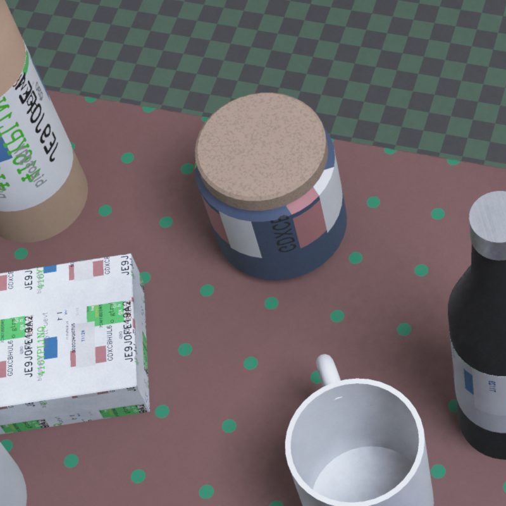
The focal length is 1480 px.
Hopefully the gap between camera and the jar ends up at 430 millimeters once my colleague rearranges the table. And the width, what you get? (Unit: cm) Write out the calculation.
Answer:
Distance from the camera ≈ 93.4 cm
Edge pixels: (206, 208), (336, 164)
Span in the image = √((336 − 206)² + (208 − 164)²) = 137 px
Real span = distance from the camera × span in the image / focal length = 93.4 × 137 / 1480 = 8.6 cm
